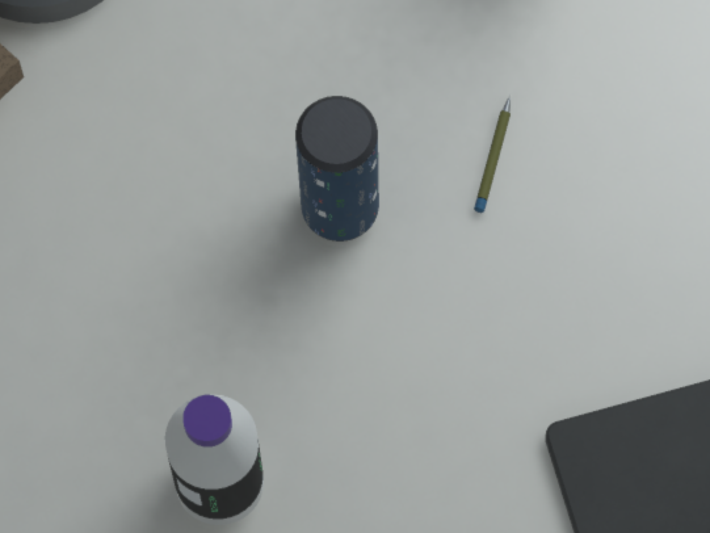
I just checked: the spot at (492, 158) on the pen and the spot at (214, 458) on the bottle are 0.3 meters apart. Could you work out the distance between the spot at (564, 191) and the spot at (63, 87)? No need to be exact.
It comes to 0.3 meters.
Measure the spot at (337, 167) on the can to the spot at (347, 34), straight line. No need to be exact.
I get 0.2 meters.
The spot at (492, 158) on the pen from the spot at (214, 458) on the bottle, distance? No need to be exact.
The stated value is 0.3 meters.
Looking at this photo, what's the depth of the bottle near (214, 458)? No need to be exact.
That's 1.8 meters.
